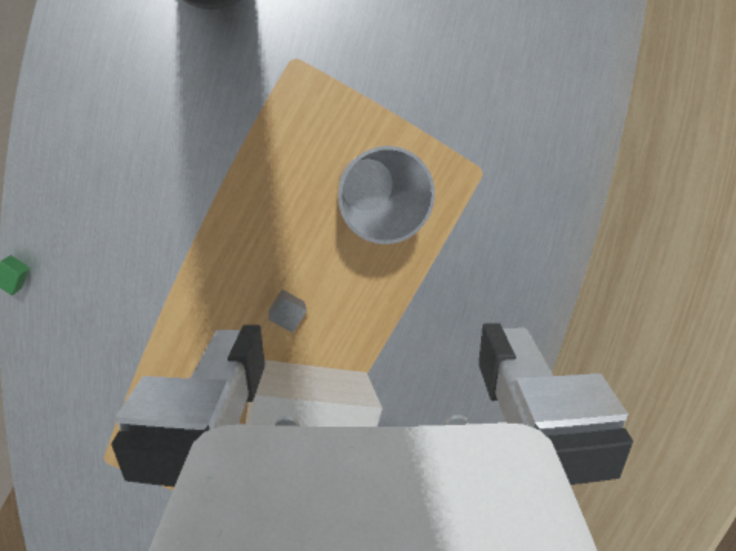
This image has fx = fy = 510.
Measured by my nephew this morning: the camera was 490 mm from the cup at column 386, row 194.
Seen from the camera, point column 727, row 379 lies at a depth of 502 mm.
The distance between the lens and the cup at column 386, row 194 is 490 mm.
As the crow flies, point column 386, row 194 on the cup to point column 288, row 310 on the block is 147 mm.
